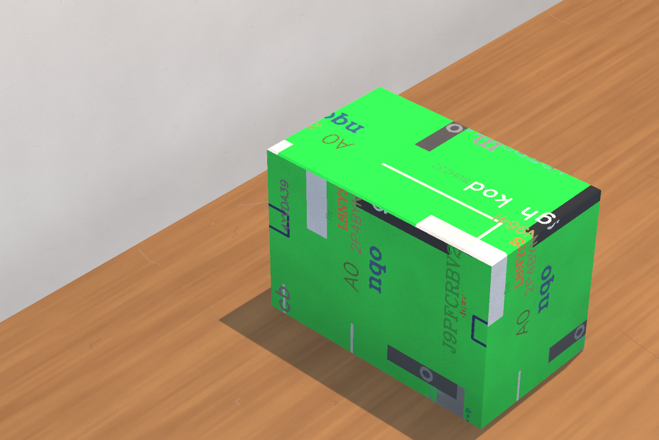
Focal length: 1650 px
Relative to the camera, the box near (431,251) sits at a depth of 0.62 m.
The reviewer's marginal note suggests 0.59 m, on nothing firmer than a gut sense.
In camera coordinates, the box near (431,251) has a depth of 0.62 m.
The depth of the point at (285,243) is 0.68 m.
